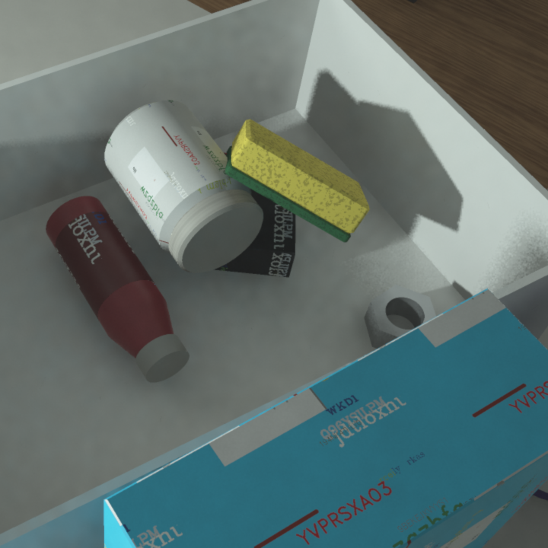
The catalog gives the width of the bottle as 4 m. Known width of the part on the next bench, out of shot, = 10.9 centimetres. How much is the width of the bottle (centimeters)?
That 4 m doesn't fit this picture. I'd estimate 4 centimetres.

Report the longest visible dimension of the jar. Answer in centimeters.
11.2 centimetres

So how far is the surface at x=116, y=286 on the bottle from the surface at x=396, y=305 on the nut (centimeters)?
18.4 centimetres

